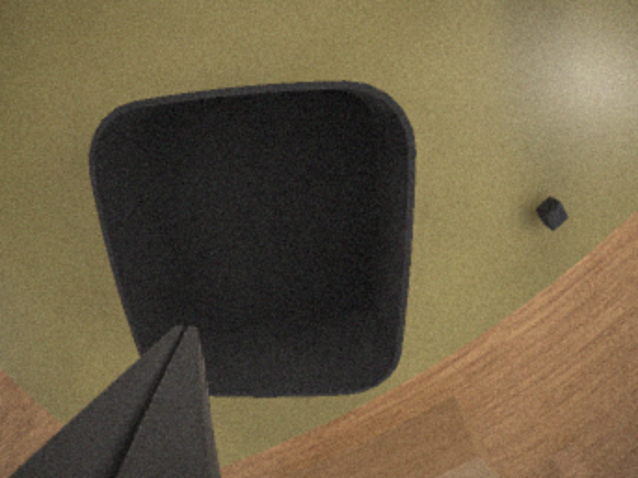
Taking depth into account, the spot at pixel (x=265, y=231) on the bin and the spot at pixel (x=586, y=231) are 28.8cm apart.
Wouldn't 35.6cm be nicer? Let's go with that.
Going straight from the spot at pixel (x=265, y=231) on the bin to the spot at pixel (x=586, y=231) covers 28.8cm.
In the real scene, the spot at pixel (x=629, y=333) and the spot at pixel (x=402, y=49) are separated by 175.5cm, point to point.
